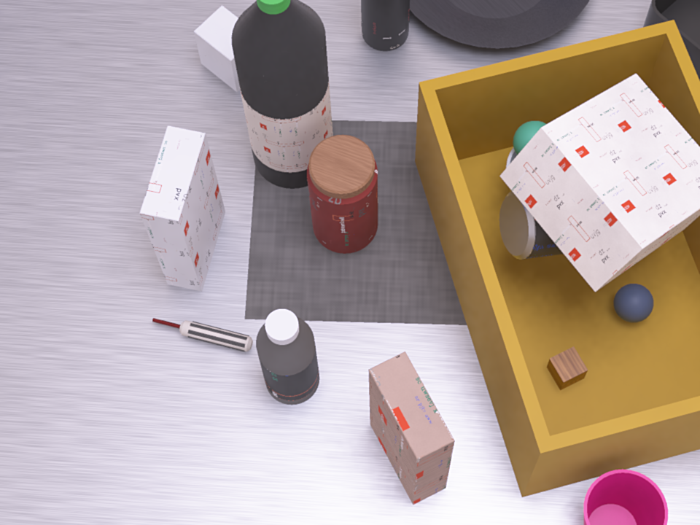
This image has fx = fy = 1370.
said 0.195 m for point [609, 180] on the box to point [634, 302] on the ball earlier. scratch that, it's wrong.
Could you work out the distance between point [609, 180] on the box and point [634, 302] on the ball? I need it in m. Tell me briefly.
I'd say 0.21 m.
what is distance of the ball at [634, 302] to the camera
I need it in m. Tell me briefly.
1.367 m or so.
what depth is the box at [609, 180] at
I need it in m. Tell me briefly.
Approximately 1.198 m.
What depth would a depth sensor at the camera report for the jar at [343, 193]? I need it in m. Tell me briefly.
Around 1.304 m.
